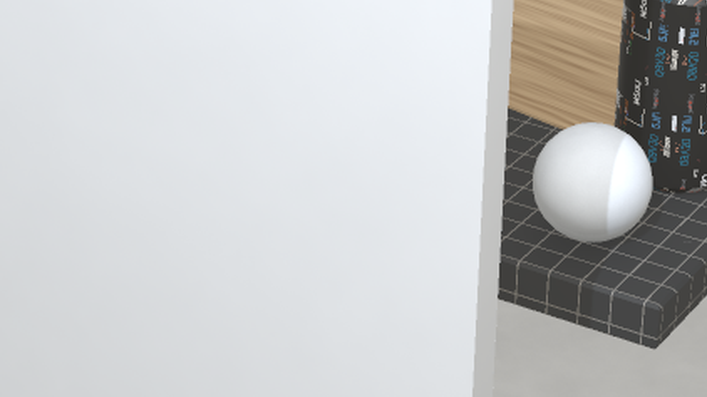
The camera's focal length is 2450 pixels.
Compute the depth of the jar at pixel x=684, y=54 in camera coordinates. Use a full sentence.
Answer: The jar at pixel x=684, y=54 sits 4.5 feet from the camera.
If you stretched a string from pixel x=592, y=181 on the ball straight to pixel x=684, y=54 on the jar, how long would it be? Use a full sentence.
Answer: The straight-line distance between pixel x=592, y=181 on the ball and pixel x=684, y=54 on the jar is 0.3 feet.
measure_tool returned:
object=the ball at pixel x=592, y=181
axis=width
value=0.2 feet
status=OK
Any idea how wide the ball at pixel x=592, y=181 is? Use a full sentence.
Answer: Width-wise, the ball at pixel x=592, y=181 comes in at 0.2 feet.
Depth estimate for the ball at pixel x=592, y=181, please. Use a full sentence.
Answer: The depth of the ball at pixel x=592, y=181 is 4.1 feet.
